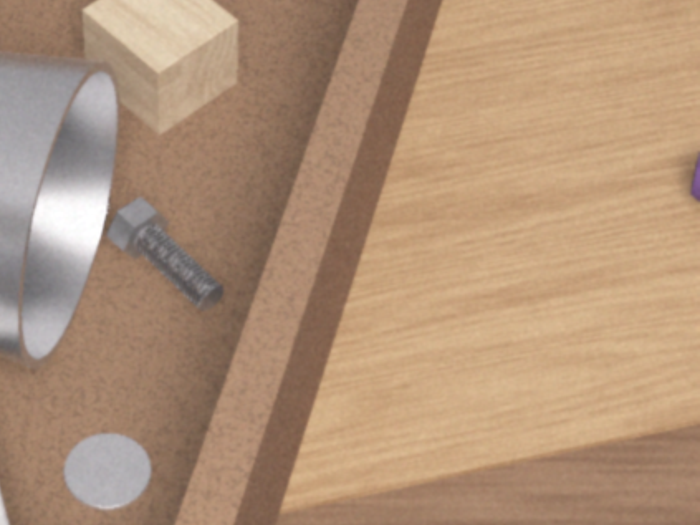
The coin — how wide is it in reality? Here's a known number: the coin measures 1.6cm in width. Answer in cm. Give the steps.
Actual span ≈ 1.6 cm (from the question)
So the width is 1.6 cm.
